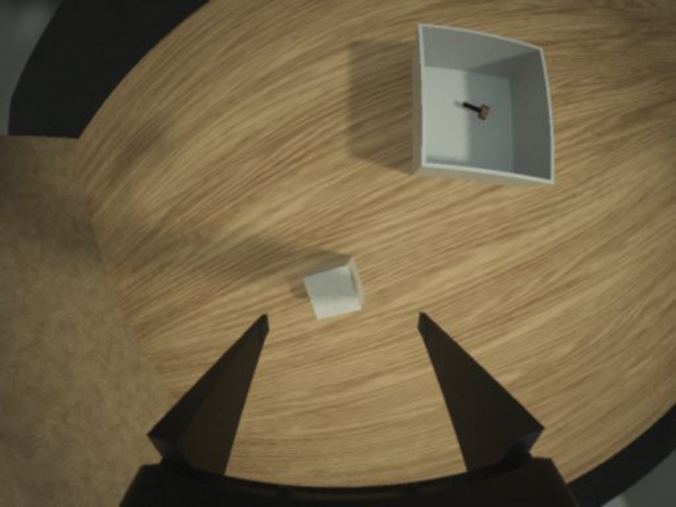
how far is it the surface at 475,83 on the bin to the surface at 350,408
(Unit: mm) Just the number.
387
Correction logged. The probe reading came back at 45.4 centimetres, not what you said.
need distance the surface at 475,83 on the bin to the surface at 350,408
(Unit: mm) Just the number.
454
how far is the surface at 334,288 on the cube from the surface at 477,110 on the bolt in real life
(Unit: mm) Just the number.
243
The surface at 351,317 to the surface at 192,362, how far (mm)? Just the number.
295
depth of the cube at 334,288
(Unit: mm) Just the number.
267
